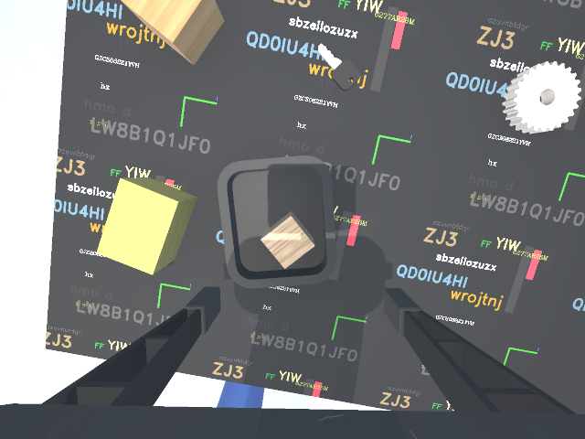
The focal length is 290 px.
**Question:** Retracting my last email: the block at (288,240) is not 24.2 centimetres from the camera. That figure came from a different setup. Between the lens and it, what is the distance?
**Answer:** approximately 23.3 centimetres

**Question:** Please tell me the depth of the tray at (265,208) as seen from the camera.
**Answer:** approximately 26 centimetres

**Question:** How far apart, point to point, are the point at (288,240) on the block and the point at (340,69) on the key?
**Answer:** approximately 14.9 centimetres

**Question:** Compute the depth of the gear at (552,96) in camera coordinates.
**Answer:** approximately 23.7 centimetres

